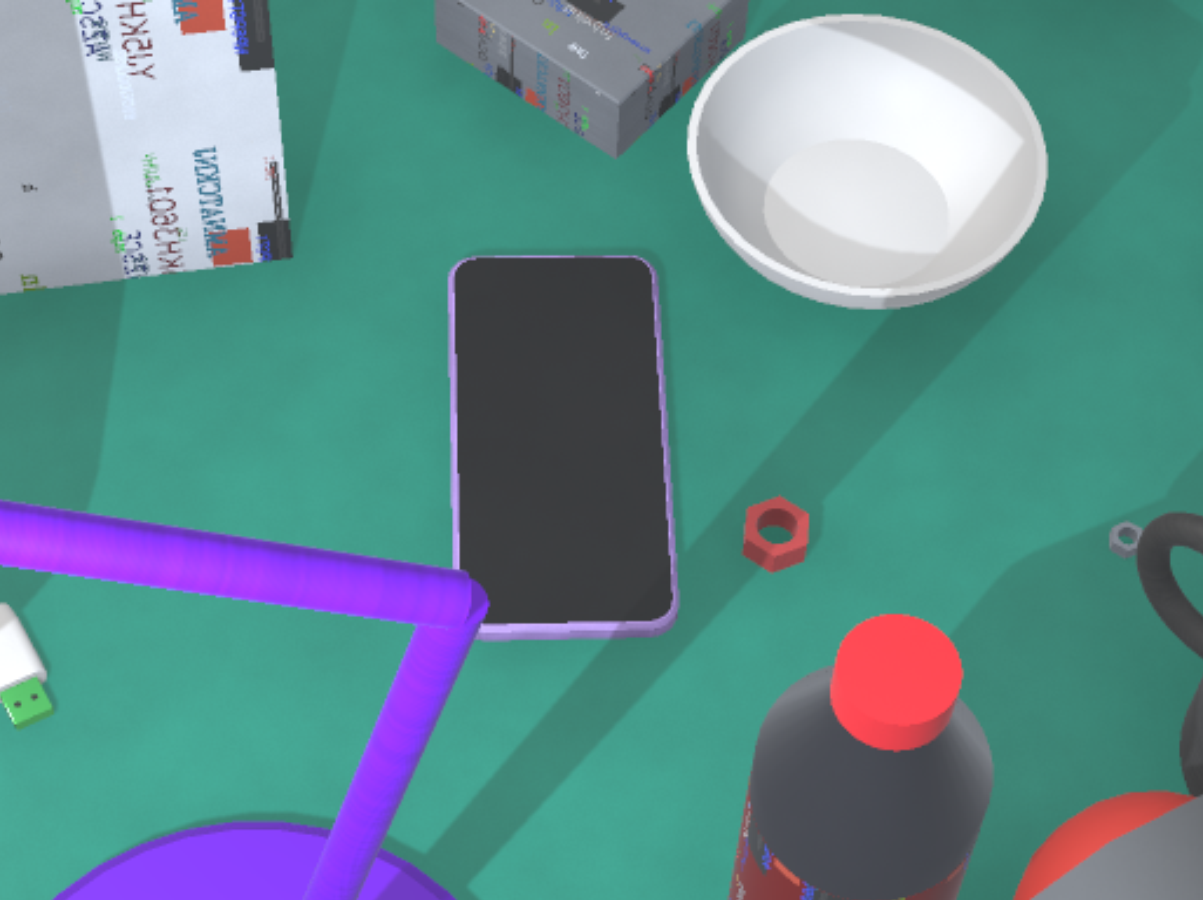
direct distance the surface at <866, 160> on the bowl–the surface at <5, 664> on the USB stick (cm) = 33
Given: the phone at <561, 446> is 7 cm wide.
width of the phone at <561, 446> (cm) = 7
